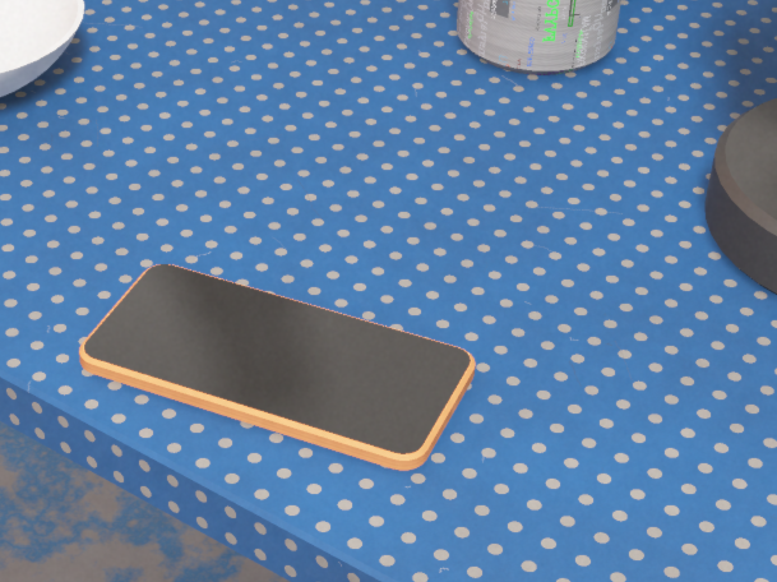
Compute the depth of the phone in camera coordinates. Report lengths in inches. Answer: Estimated at 27.4 inches.
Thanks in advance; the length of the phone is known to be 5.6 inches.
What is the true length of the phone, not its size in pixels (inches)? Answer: No need to estimate: it's 5.6 inches.
